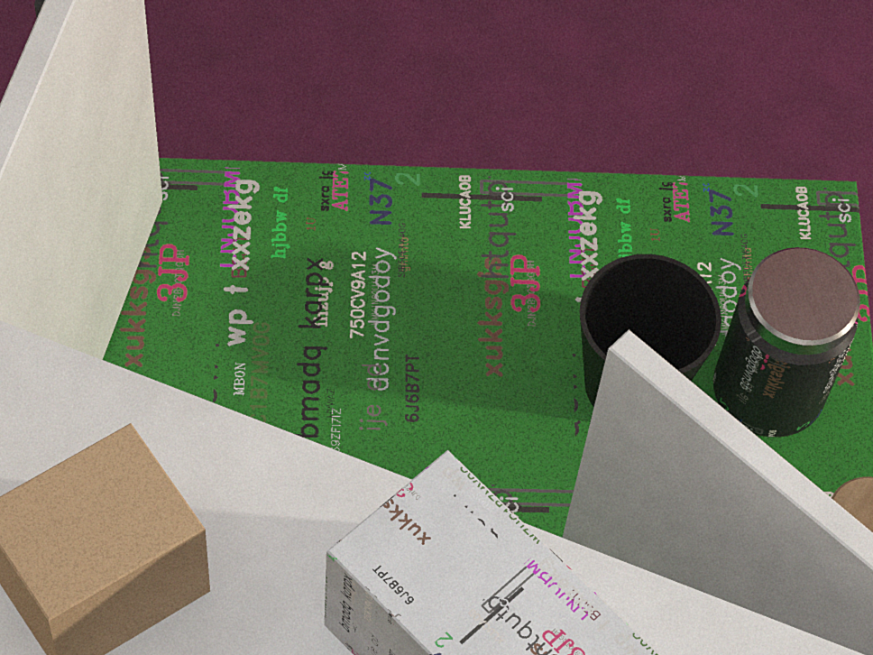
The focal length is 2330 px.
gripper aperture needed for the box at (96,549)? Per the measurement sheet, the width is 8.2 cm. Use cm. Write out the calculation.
Physical span = 8.2 cm (your figure)
There's nothing to calculate: the width is 8.2 cm.
